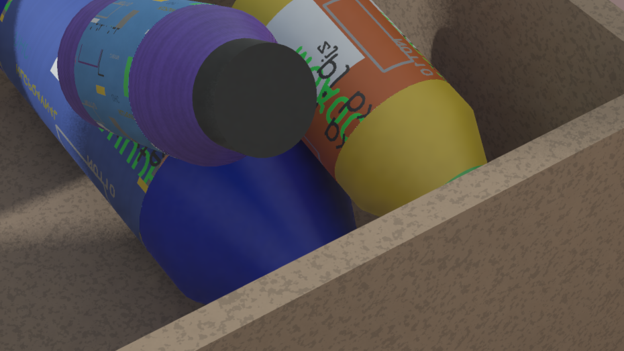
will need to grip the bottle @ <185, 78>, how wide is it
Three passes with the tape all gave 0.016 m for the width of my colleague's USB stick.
0.04 m

